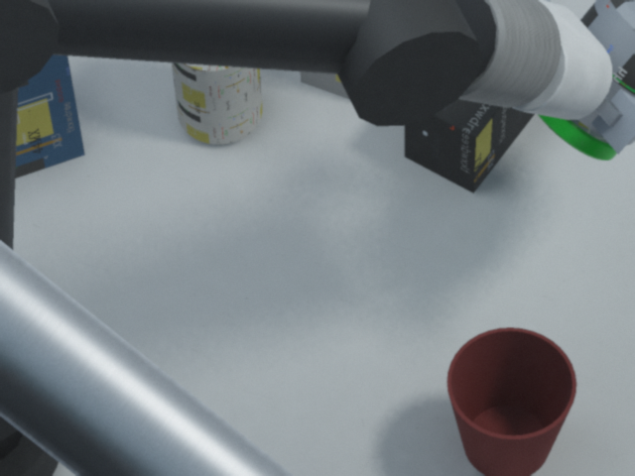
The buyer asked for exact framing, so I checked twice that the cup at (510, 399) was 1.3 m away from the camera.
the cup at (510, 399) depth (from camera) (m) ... 1.3
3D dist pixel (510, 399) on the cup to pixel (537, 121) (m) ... 0.2
